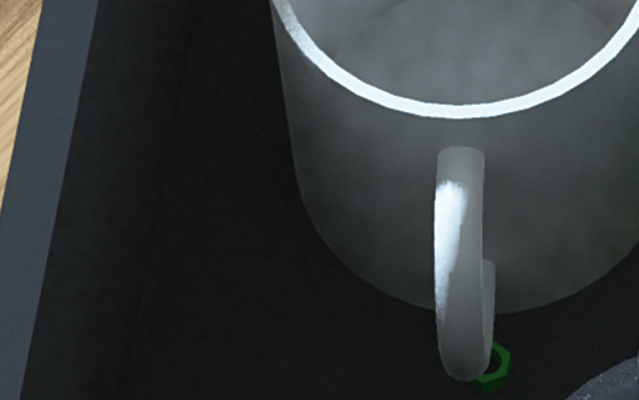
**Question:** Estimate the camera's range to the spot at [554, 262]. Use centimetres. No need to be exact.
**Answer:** 146 centimeters

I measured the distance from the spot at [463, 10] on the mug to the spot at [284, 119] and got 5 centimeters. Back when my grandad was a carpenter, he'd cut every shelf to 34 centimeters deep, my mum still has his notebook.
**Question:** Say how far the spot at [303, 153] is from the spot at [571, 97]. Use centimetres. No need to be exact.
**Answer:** 9 centimeters

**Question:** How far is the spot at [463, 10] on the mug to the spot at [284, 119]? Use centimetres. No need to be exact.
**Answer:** 5 centimeters

